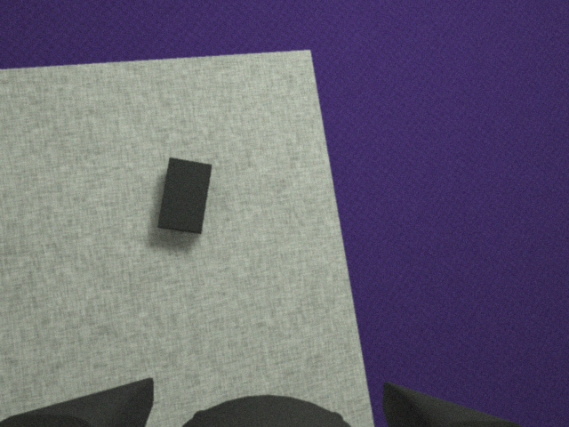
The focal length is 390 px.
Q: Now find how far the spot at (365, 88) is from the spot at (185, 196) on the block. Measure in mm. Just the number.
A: 1012
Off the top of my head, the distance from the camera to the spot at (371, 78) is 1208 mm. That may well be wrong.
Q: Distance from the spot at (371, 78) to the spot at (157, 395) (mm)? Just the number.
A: 1153
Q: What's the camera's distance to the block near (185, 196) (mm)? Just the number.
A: 419
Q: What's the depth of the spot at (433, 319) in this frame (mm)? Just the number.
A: 1251
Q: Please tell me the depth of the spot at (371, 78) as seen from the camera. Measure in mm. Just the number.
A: 1280
